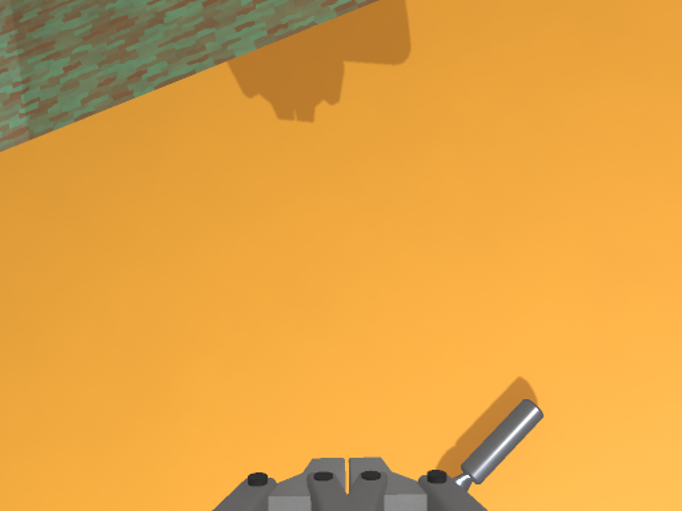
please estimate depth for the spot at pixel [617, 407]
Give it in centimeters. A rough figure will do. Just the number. 31
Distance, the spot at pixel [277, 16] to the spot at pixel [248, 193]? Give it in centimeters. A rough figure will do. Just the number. 115
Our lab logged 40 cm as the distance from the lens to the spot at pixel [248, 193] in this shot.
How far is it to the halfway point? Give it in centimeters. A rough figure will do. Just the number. 20
